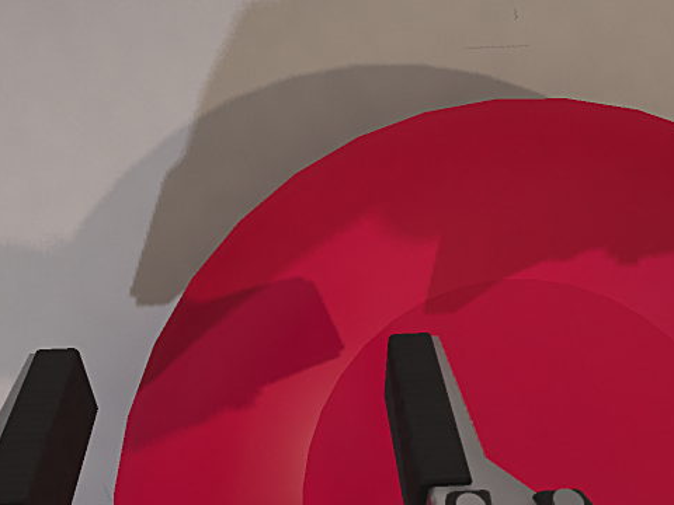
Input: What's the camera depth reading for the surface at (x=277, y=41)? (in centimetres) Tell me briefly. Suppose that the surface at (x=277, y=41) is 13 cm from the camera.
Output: 13 cm from the camera.
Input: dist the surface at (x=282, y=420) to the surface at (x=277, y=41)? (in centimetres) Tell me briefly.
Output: 8 cm
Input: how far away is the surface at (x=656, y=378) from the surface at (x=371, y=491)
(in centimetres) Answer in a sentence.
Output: It comes to 6 cm.
